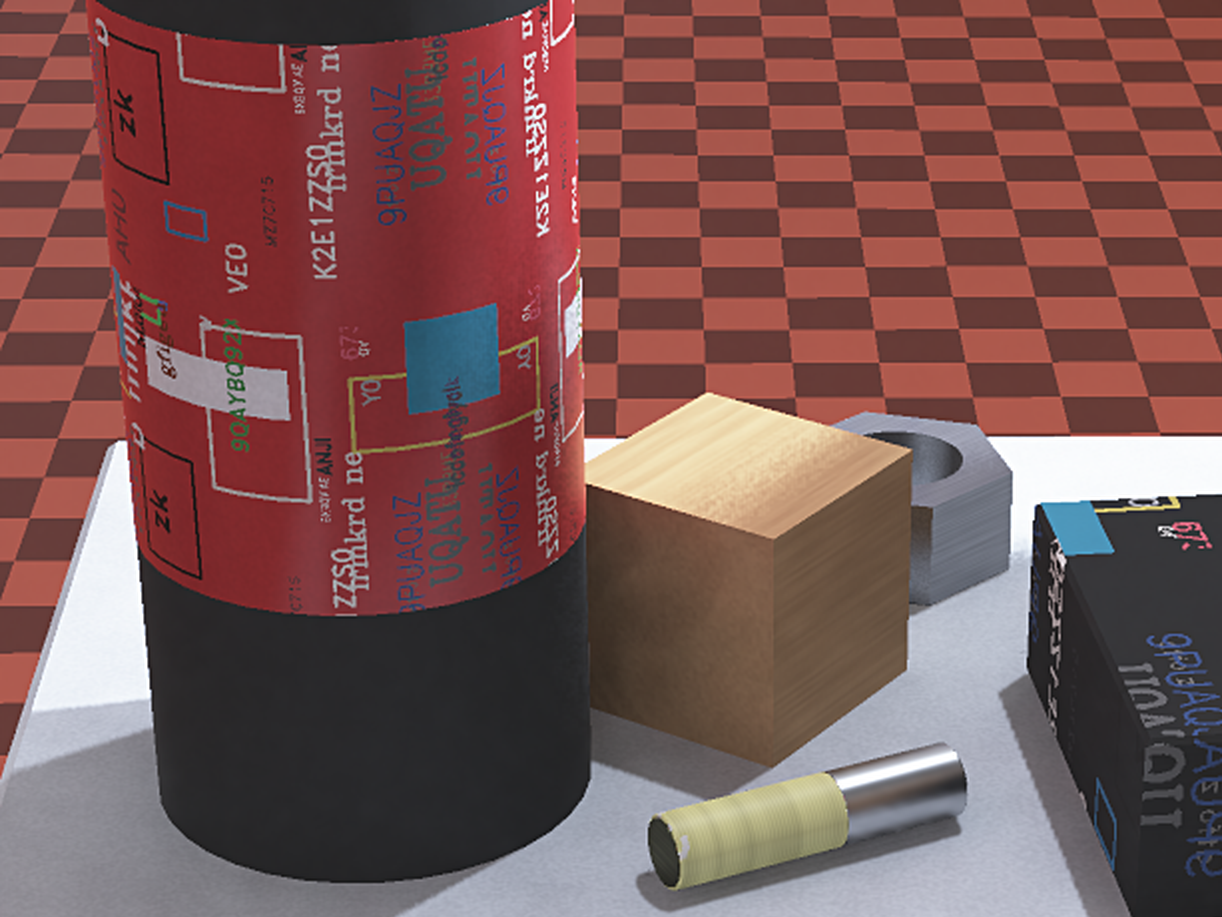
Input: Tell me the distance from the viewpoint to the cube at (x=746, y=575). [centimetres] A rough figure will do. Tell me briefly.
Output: Maybe 49 cm.
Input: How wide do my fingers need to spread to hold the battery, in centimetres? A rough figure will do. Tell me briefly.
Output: My estimate is 1 cm.
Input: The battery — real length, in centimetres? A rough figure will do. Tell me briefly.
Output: 4 cm end to end.
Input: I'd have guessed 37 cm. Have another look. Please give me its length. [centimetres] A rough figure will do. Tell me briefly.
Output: Around 4 cm, longest side.
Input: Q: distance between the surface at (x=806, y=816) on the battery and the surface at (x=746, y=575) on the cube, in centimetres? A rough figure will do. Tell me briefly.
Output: They're about 4 cm apart.
